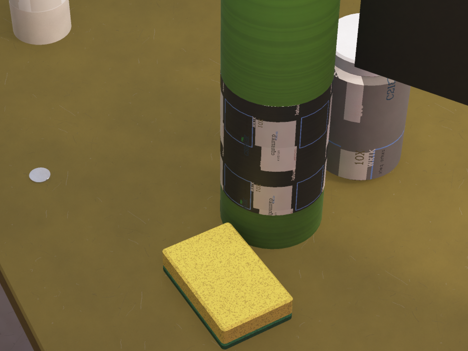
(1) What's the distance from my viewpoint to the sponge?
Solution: Somewhere near 928 millimeters.
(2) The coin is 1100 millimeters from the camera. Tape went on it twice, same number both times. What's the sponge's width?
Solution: 70 millimeters
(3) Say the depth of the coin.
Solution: According to the information above, 1100 millimeters.
